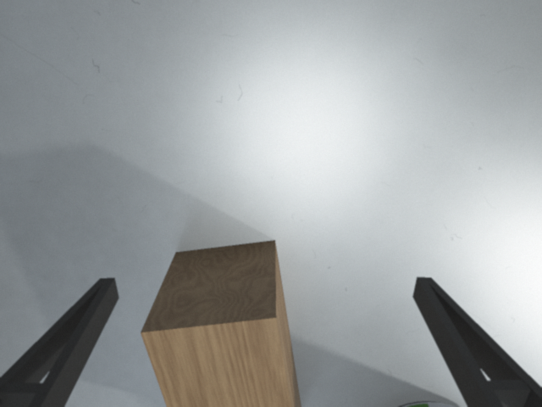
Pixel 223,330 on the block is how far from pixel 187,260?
about 5.4cm
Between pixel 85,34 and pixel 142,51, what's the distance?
about 2.4cm
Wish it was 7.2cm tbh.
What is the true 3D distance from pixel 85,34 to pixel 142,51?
about 2.4cm
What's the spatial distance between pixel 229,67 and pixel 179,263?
about 9.5cm
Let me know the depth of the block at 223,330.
about 14.8cm
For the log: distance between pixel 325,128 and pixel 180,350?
about 11.2cm
